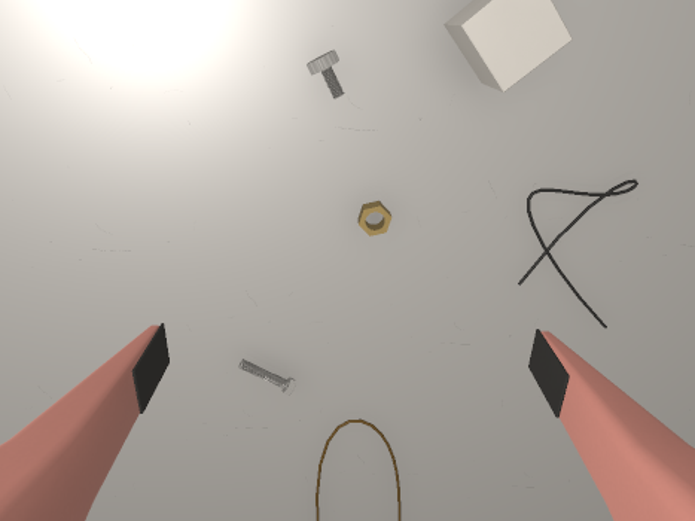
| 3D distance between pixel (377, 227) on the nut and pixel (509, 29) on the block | 18.5 cm |
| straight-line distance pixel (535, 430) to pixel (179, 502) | 42.5 cm |
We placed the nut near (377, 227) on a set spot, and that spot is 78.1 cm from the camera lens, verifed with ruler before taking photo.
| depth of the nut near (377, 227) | 78.1 cm |
